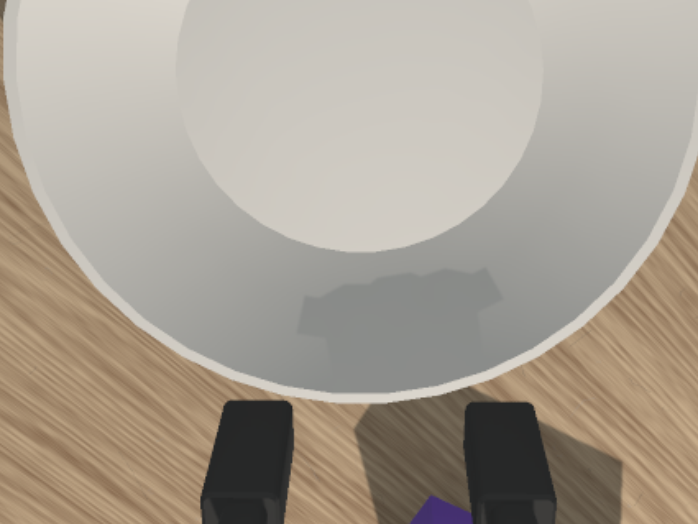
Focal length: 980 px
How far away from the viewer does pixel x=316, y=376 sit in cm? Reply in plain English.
26.4 centimetres.

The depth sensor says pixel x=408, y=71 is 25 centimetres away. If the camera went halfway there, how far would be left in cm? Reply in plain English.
That would be 12.5 centimetres.

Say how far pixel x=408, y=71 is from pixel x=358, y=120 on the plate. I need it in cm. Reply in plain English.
Straight line: 1.8 centimetres.

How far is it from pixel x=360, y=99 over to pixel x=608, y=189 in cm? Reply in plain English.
Straight line: 6.8 centimetres.

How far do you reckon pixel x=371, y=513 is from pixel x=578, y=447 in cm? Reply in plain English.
7 centimetres

